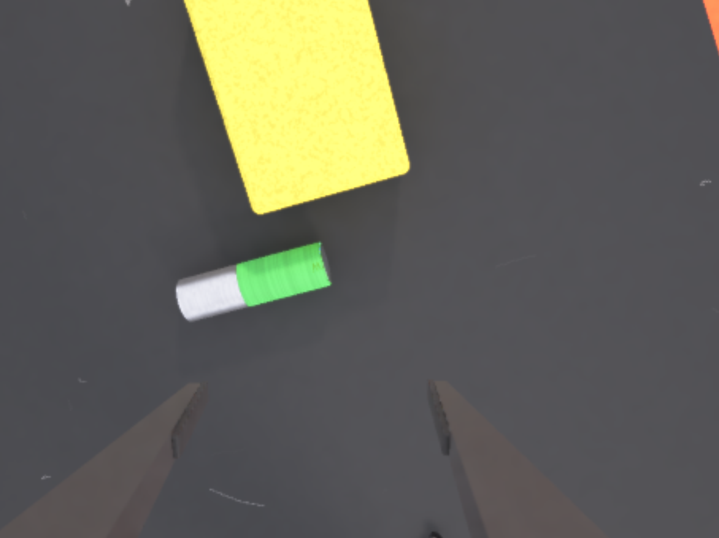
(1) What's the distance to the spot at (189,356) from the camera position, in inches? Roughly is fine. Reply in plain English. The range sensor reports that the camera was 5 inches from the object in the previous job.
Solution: It's roughly 11 inches from the lens.
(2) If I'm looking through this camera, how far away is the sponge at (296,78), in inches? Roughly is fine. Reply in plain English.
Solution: About 9 inches.
